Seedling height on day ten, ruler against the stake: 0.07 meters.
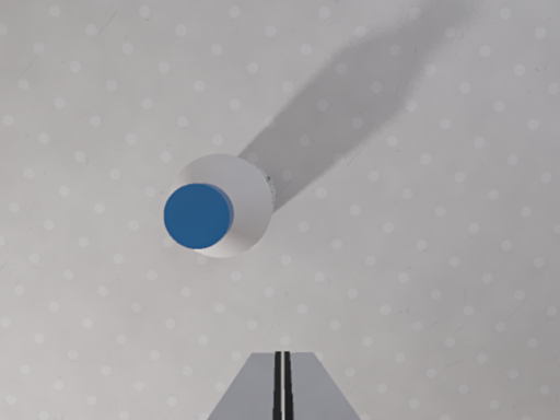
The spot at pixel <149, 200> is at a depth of 0.33 meters.
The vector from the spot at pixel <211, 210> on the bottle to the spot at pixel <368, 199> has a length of 0.22 meters.
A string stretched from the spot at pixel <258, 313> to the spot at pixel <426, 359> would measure 0.19 meters.
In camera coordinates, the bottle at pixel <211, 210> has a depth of 0.15 meters.
